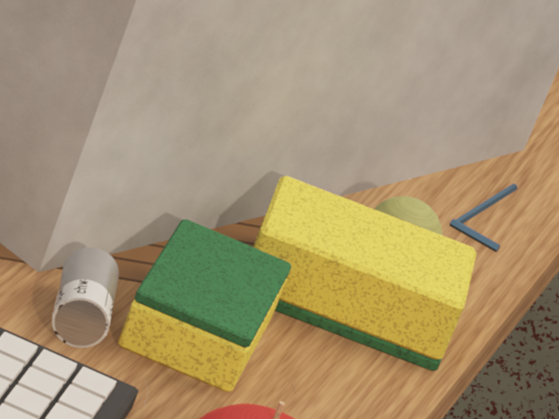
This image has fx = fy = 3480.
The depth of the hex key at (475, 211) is 1.83 metres.
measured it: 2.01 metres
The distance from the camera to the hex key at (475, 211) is 2.01 metres.
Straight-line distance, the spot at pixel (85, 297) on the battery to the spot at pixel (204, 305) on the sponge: 0.06 metres.
